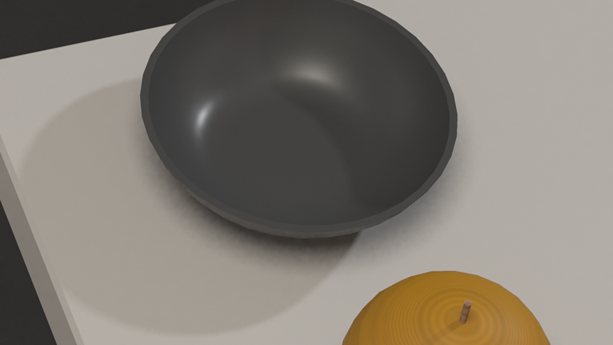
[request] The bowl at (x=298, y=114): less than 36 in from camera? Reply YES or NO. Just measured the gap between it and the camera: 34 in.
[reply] YES.
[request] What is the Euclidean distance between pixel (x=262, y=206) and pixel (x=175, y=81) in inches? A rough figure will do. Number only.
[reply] 2
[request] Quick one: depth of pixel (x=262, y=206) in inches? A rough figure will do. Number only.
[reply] 33
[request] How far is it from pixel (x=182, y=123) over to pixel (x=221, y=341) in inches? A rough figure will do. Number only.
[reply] 3
